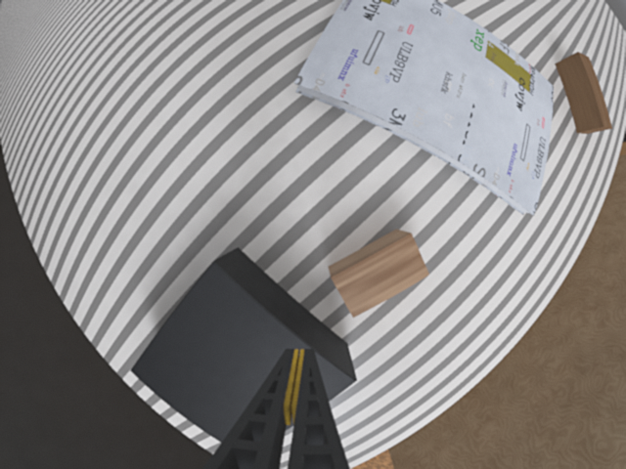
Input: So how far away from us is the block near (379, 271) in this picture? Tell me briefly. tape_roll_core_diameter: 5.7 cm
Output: It's about 14 cm away.
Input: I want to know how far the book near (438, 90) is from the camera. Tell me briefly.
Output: Maybe 14.1 cm.
